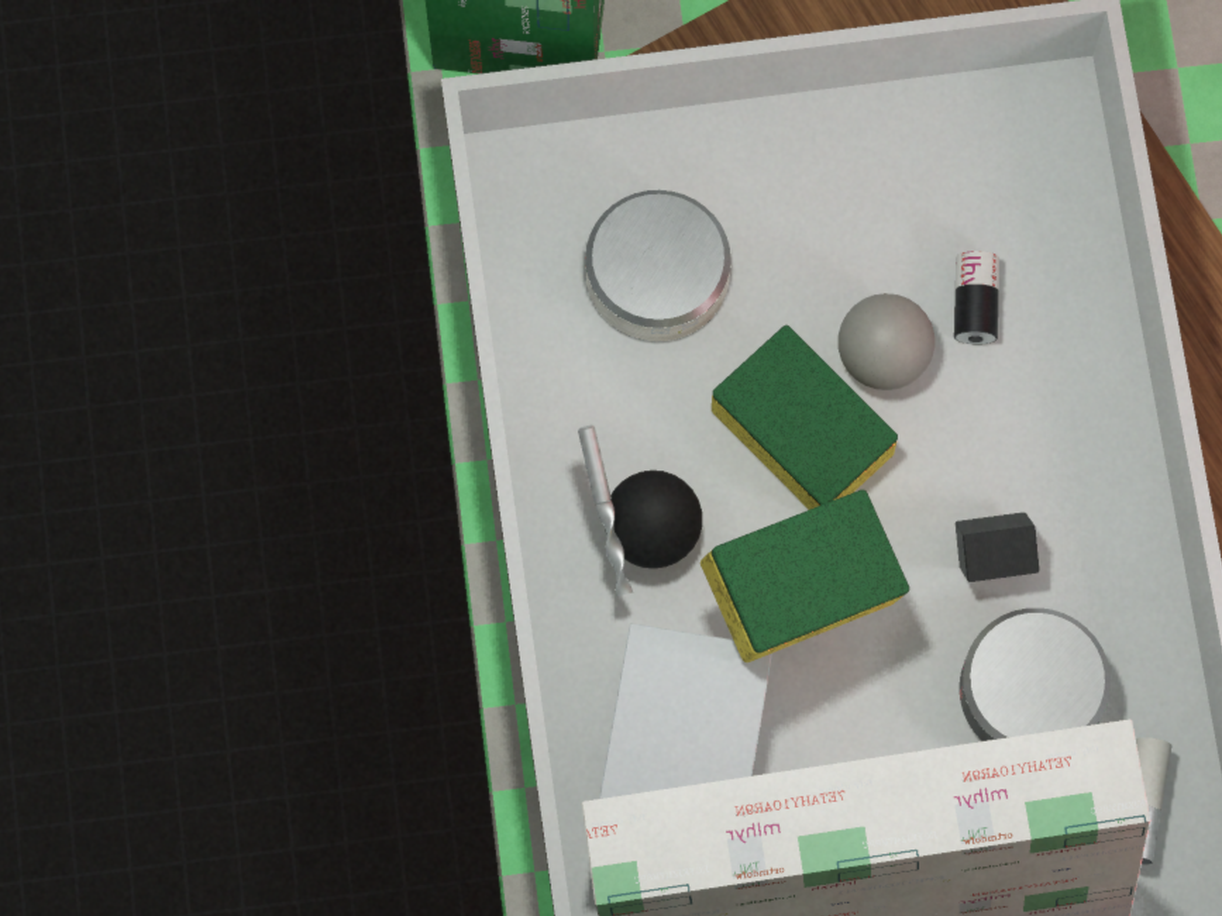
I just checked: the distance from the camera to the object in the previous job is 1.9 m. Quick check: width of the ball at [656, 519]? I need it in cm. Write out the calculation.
Depth: about 229.7 cm
Endpoints: (616, 533), (698, 502)
Apparent size = sqrt((698 - 616)^2 + (533 - 502)^2) = 88 px
Focal length: about 4030 px
Actual size = depth * apparent size / focal length = 229.7 * 88 / 4030 = 5.0 cm
